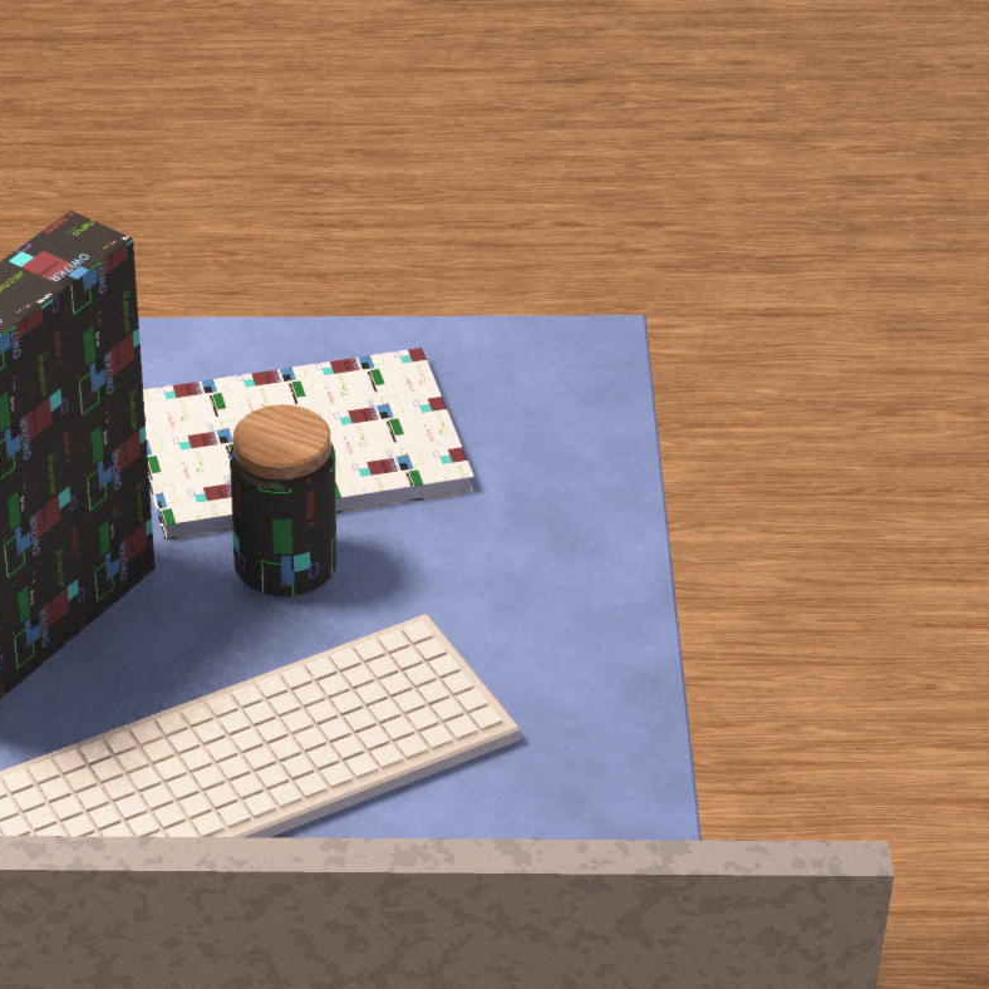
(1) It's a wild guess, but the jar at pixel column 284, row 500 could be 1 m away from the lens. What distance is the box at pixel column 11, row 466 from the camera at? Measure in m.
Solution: 2
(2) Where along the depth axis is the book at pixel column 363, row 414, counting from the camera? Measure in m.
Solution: 2.3
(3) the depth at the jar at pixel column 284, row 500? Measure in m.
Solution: 2.1
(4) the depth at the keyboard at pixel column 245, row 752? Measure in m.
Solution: 2.1
